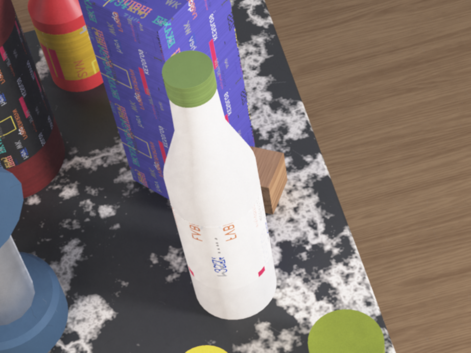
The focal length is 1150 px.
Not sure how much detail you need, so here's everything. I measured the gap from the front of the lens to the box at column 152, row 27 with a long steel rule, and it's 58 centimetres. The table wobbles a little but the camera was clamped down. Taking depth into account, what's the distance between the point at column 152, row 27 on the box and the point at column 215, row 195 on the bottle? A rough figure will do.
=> 9 centimetres.
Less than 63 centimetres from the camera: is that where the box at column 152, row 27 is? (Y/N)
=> Y.
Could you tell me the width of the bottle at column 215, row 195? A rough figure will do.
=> 5 centimetres.
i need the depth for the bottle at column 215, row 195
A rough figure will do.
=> 56 centimetres.
